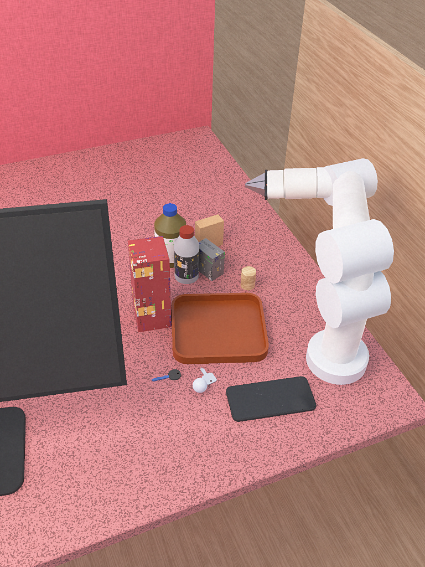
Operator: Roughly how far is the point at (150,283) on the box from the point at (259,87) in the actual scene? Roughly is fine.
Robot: about 103 inches
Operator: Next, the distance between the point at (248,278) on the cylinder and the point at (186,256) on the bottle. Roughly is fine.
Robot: about 6 inches
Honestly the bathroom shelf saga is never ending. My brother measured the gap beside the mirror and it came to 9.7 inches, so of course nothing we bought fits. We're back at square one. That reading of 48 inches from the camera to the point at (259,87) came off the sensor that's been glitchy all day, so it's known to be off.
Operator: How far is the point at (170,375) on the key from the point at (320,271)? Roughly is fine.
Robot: about 18 inches
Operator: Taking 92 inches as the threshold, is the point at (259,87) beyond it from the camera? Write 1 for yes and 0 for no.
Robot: 1
